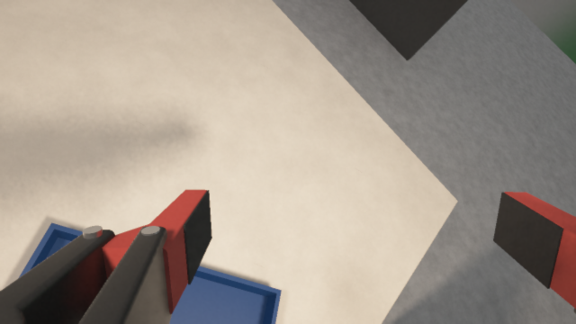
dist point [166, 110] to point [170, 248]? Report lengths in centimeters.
42.9
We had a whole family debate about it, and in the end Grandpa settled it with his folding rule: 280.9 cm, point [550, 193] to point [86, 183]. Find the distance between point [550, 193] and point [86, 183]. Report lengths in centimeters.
280.9
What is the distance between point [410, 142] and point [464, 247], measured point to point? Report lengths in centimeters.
62.2
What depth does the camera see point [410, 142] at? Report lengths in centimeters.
199.3
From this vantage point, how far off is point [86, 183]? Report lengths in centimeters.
42.2
